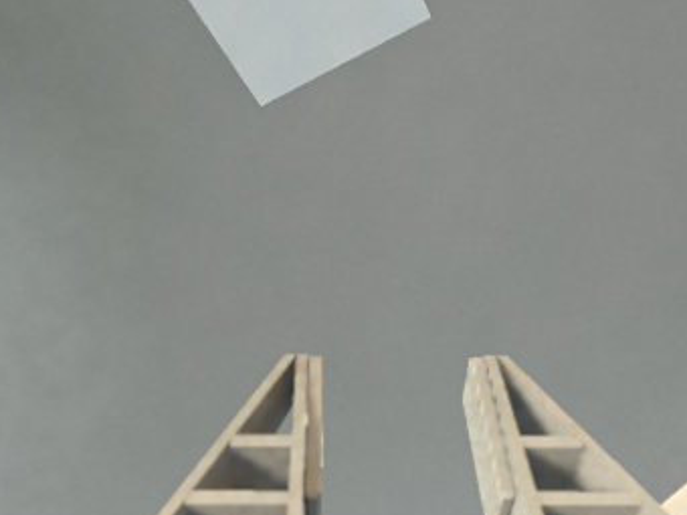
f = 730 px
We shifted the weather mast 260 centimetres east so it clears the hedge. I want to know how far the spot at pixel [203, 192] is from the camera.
The camera is separated from the spot at pixel [203, 192] by 37 centimetres.
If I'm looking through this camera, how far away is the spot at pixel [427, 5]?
In camera coordinates, the spot at pixel [427, 5] has a depth of 32 centimetres.
